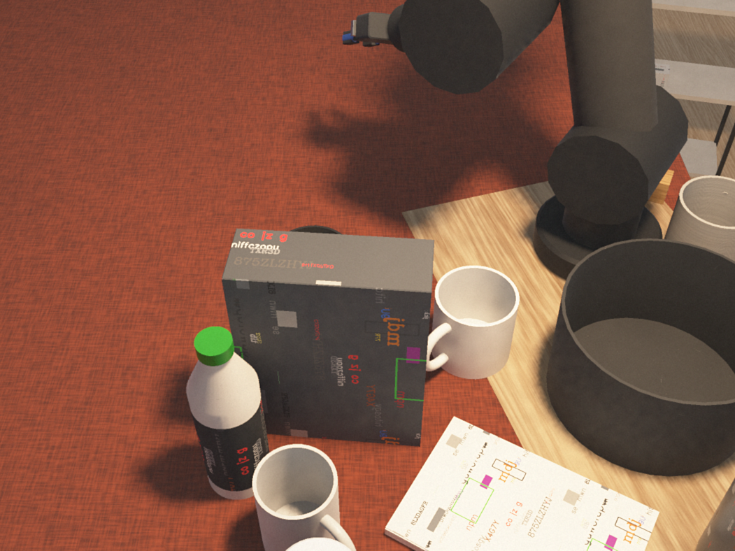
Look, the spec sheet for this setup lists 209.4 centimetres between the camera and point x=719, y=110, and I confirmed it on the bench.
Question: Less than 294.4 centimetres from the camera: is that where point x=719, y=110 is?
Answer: Yep.

